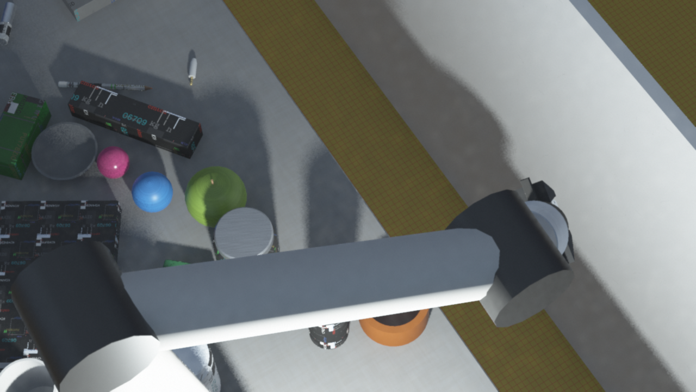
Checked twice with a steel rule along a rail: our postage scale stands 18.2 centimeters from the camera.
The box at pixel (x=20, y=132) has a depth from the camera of 200.7 centimeters.
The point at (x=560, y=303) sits 249.4 centimeters from the camera.
